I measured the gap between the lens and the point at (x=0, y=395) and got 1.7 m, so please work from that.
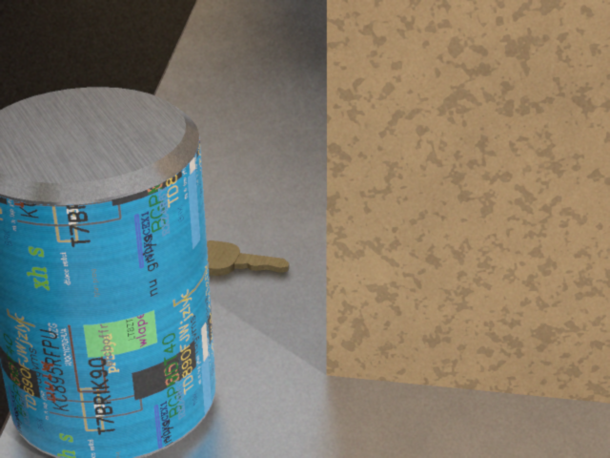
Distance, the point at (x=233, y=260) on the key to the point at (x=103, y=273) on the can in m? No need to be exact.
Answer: 0.14
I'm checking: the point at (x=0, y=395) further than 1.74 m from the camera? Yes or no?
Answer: no
